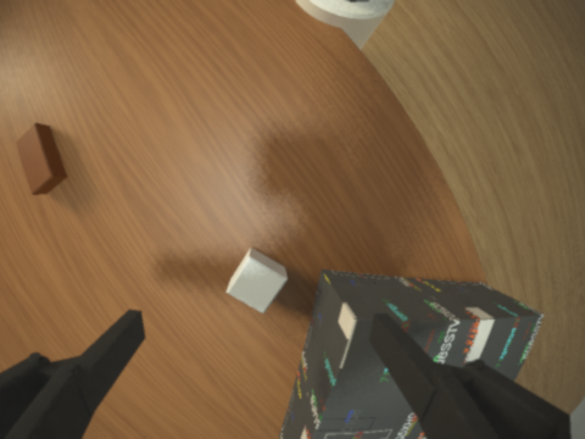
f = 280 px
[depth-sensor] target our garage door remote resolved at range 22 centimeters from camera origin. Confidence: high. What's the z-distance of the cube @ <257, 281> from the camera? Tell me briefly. Roughly 17.8 centimeters.
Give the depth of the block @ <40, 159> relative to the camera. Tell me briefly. About 15.7 centimeters from the camera.
